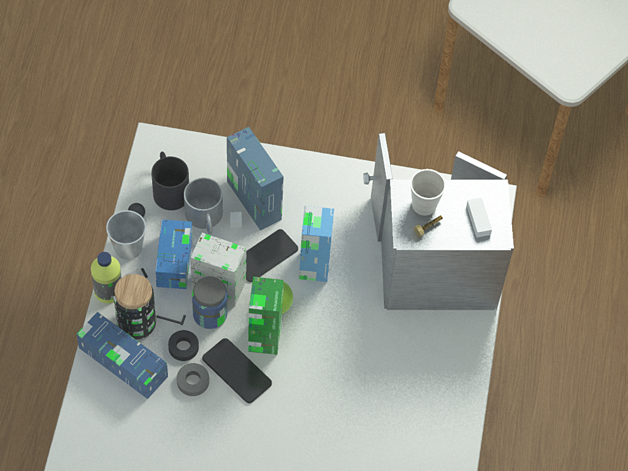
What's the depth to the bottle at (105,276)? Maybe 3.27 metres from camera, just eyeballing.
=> 3.8 metres
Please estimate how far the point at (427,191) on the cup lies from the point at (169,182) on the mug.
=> 0.65 metres
